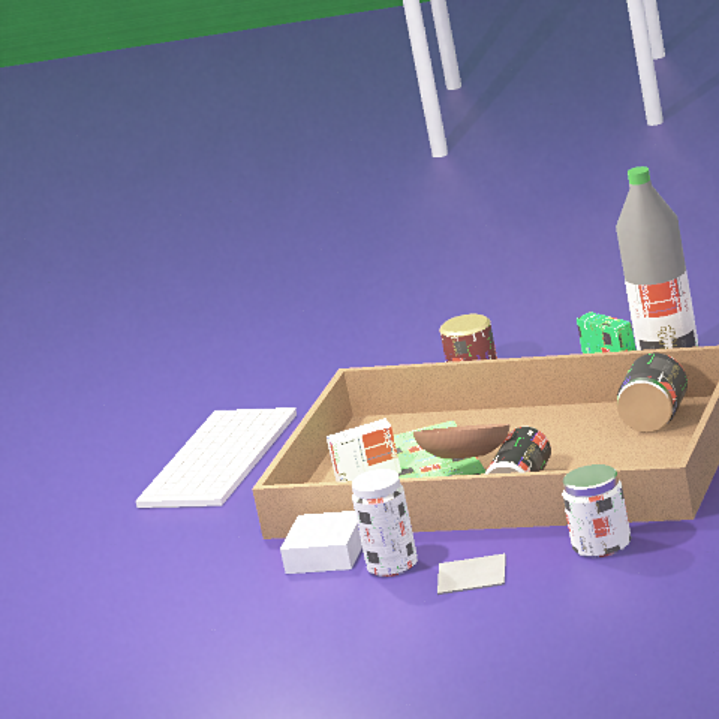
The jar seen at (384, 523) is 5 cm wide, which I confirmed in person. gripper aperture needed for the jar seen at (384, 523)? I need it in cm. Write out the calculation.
Real size ~ 5.0 cm (given)
There's nothing to calculate: the width is 5.0 cm.
